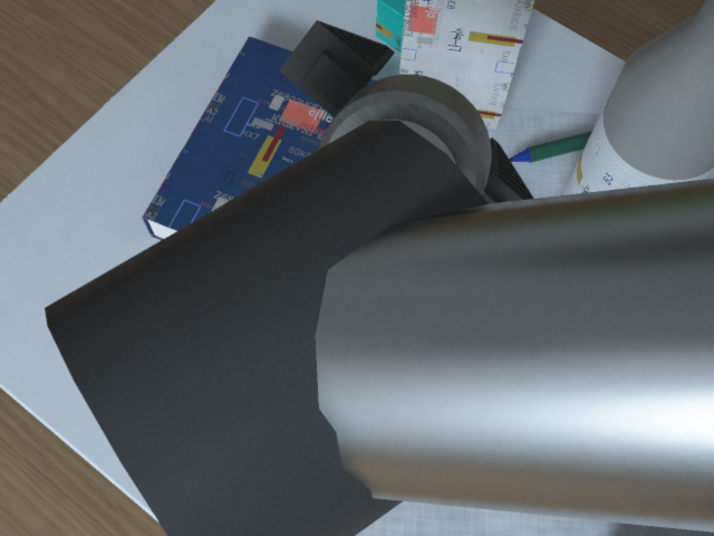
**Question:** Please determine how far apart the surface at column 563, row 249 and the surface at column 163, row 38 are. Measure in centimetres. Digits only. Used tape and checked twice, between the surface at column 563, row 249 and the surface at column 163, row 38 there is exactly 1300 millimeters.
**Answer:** 130

